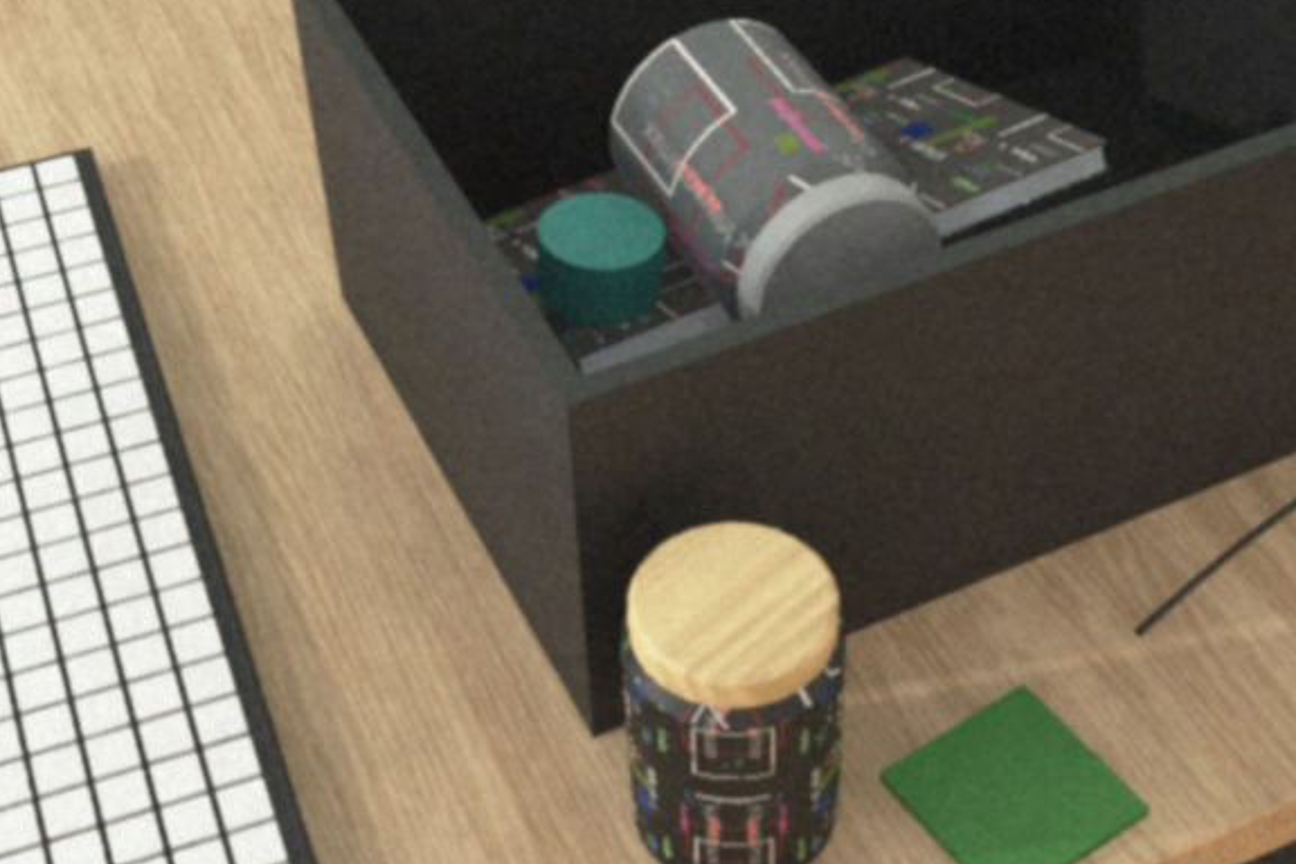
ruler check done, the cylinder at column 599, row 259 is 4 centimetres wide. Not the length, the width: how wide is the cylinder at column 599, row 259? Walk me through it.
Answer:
Physical span = 4.0 cm, as given
There's nothing to calculate: the width is 4.0 cm.
